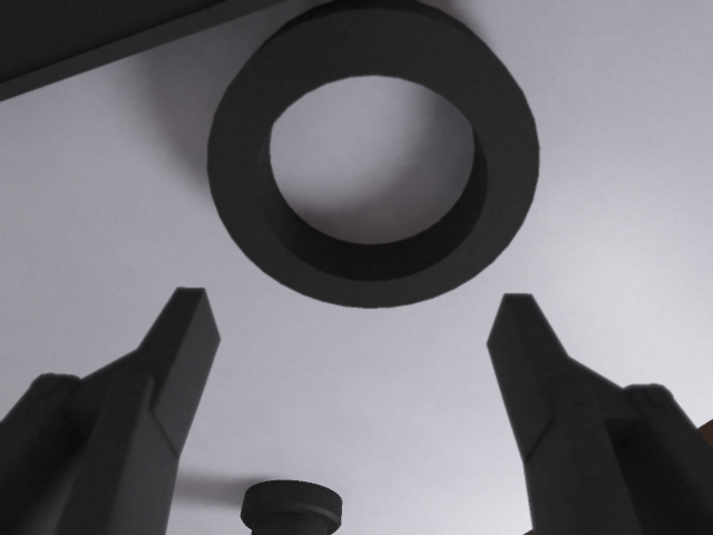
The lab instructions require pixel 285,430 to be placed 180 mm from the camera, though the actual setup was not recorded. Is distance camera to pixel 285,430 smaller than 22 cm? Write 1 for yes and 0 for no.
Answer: 0
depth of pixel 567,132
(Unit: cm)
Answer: 14.3 cm
